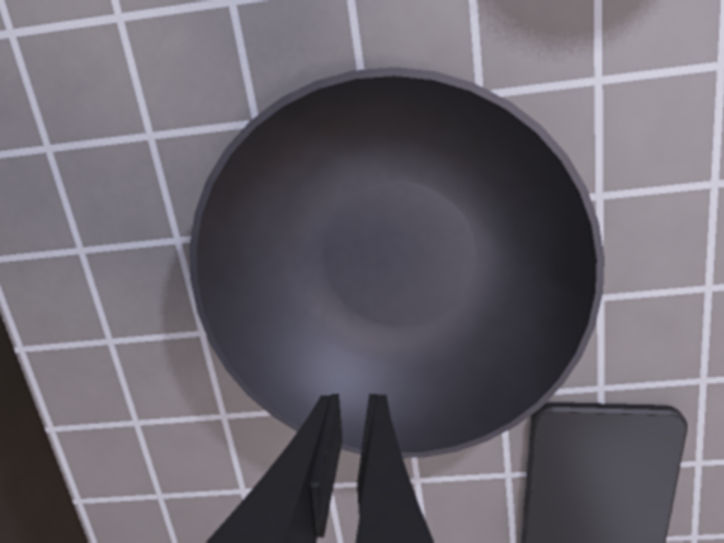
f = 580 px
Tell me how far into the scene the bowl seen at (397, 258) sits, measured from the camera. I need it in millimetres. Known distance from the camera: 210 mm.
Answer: 210
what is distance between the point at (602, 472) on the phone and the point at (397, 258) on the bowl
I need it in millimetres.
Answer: 121
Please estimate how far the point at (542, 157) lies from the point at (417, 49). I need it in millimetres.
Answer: 56
